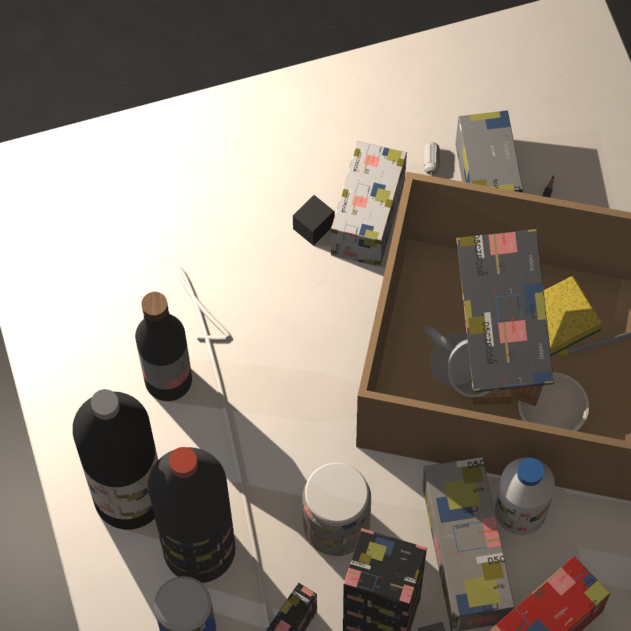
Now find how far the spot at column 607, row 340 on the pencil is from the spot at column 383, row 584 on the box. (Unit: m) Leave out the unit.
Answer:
0.51
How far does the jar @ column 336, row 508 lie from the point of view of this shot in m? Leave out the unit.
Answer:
2.49
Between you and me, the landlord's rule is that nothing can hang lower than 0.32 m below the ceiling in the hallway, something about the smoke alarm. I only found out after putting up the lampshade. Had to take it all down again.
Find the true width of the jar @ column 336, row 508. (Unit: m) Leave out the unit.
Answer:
0.08
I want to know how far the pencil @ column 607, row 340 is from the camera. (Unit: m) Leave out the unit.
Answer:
2.69
